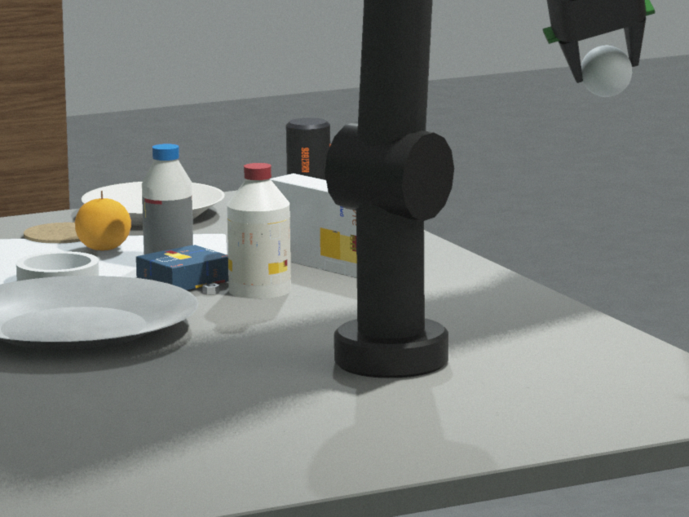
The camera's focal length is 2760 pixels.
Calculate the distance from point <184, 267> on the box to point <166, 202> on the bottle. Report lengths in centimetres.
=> 10 cm
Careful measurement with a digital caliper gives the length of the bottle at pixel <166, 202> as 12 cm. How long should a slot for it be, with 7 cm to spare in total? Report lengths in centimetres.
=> 19 cm
